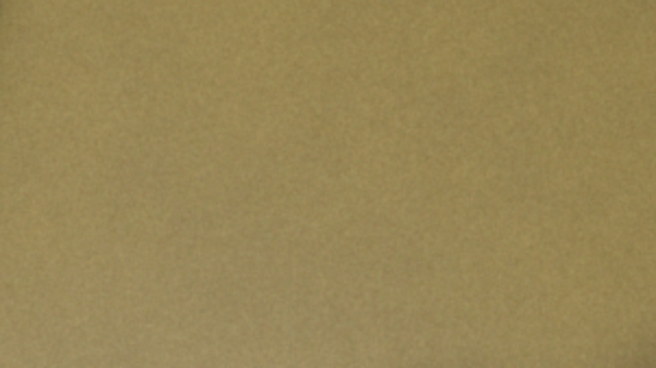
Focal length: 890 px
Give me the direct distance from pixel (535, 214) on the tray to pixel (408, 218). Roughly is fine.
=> 3 cm
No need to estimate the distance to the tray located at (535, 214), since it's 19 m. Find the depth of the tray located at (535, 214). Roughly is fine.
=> 19 m can't be right. It looks like about 19 cm.
